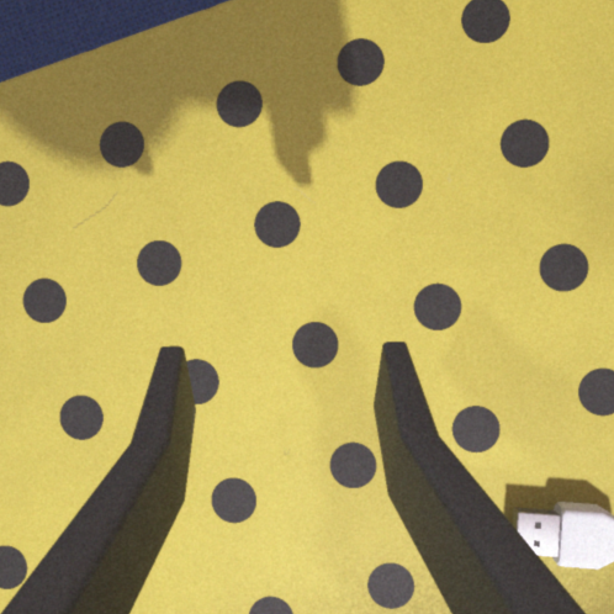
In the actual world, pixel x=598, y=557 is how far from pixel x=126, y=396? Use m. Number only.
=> 0.145
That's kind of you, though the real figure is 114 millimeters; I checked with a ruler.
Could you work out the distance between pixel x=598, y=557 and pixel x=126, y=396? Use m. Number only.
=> 0.114
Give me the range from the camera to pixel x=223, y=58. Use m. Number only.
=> 0.136
